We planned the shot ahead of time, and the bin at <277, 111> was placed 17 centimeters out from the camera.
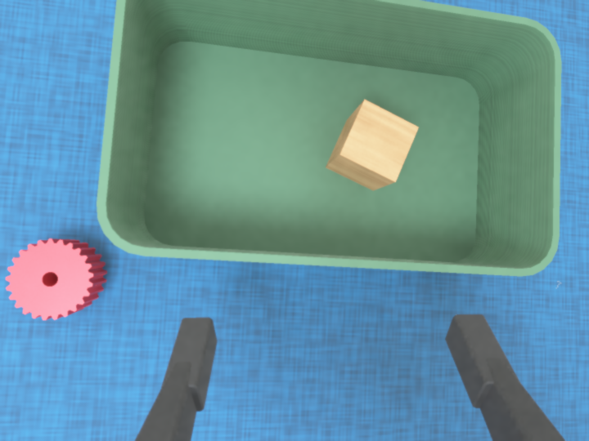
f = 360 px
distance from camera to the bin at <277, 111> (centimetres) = 17
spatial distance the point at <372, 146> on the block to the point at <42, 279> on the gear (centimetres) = 14
